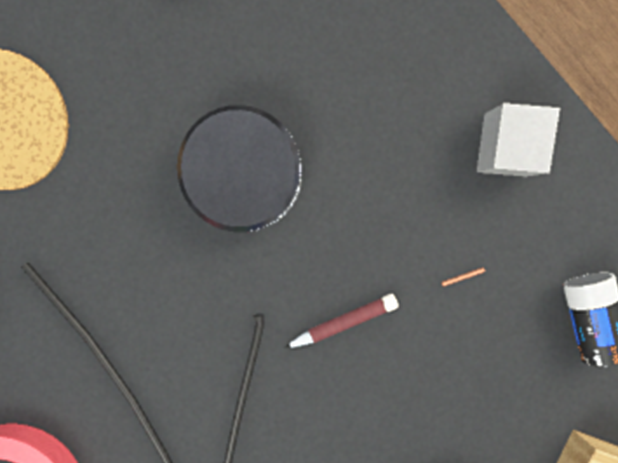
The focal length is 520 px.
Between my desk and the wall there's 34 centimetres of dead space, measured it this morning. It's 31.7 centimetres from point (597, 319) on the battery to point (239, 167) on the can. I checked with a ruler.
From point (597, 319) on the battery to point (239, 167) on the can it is 31.7 centimetres.
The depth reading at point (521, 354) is 46.1 centimetres.
